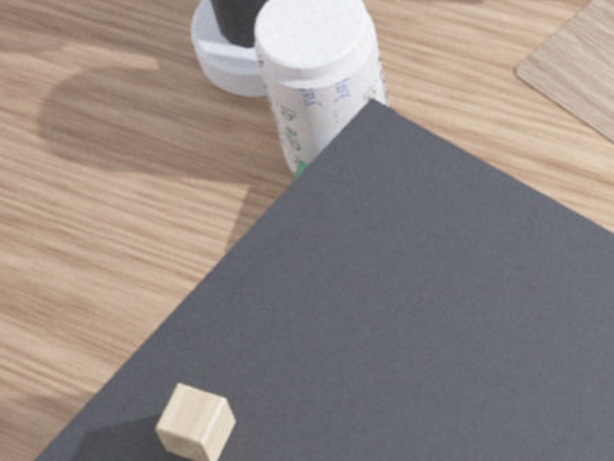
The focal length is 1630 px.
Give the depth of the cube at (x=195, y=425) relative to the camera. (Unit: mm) 741 mm
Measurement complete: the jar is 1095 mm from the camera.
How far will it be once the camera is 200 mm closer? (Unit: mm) 895 mm
